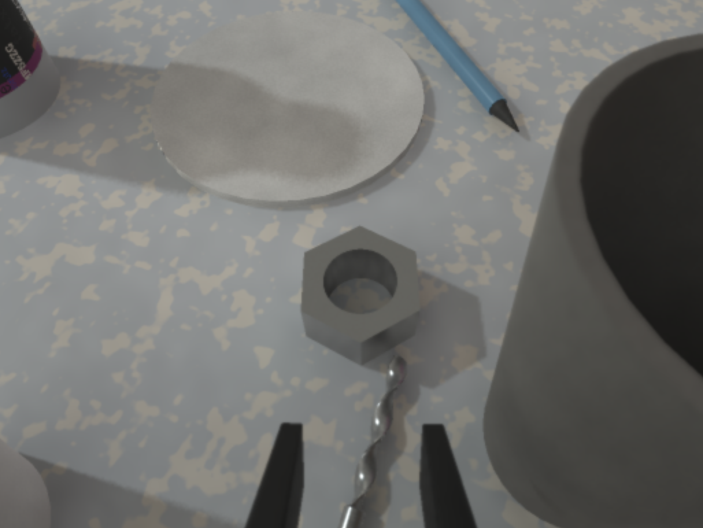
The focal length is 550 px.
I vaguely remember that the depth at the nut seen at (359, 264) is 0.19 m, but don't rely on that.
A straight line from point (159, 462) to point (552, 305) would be 0.12 m long.
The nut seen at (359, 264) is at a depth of 0.16 m.
